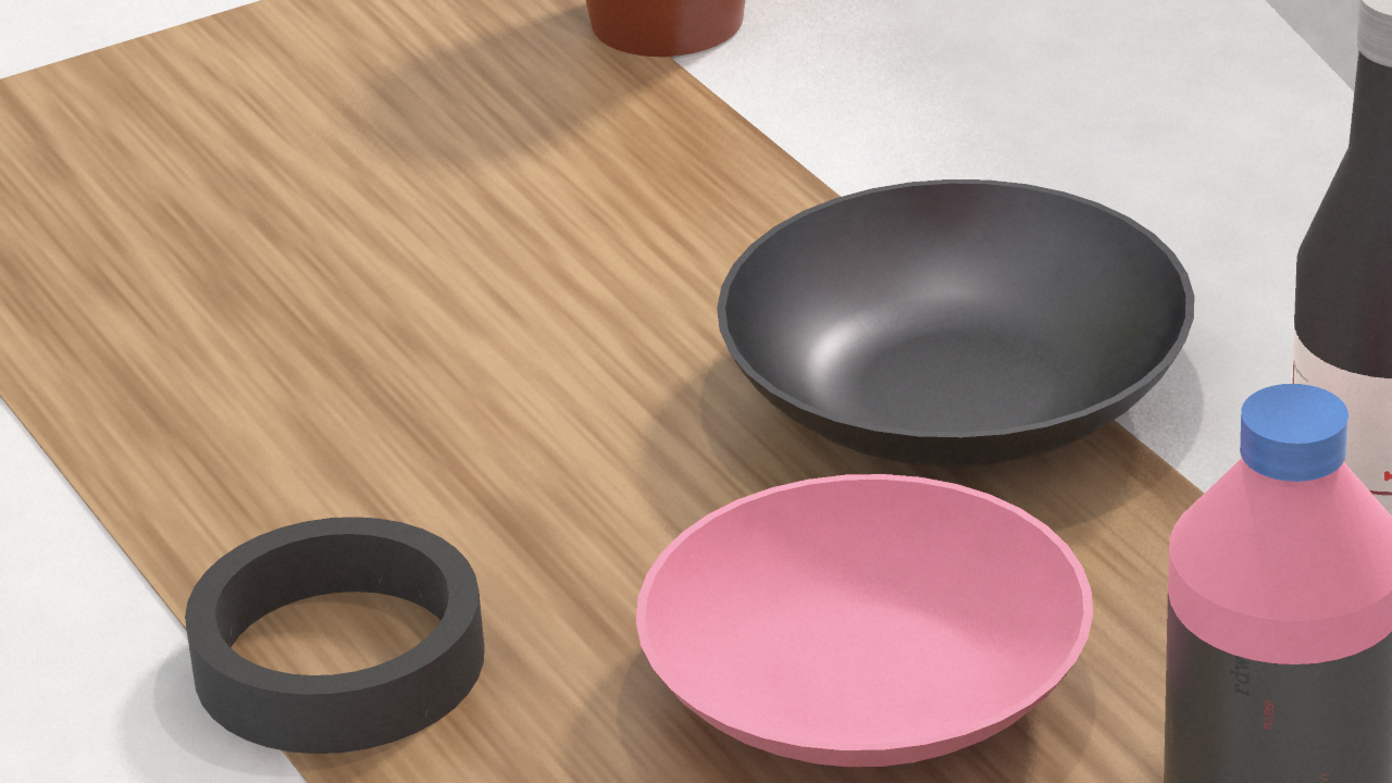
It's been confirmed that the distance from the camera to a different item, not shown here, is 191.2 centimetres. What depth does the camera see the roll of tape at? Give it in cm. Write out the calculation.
Physical span ≈ 9.4 cm
Opposite edges: (190, 656), (481, 614)
Span in pixels = √((481 - 190)² + (656 - 614)²) = 294 px
Focal length ≈ 3970 px
Depth = focal length × physical span / span in pixels = 3970 × 9.4 / 294 = 126.9 cm
